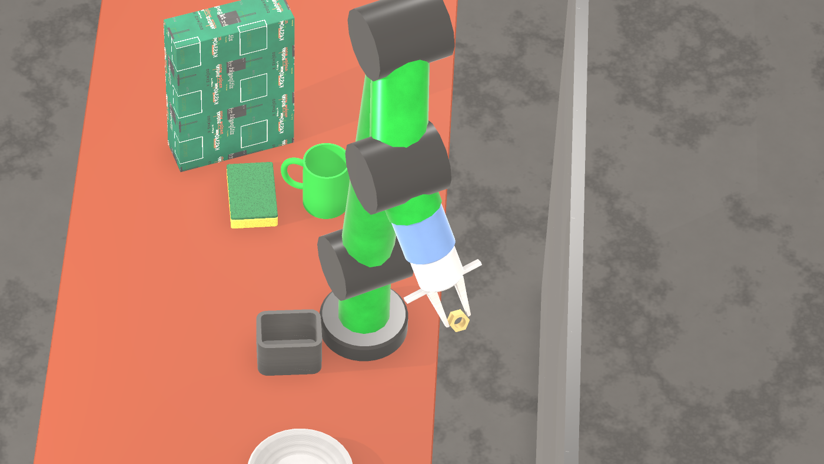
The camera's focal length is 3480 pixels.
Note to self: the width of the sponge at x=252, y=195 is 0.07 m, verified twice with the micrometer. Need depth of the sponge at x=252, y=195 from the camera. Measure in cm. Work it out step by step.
True size ≈ 7.0 cm (as stated)
Edge pixels: (228, 197), (275, 193)
Size in the image = sqrt((275 - 228)^2 + (197 - 193)^2) = 47 px
Depth = focal length * true size / size in the image = 3480 * 7.0 / 47 = 518.3 cm
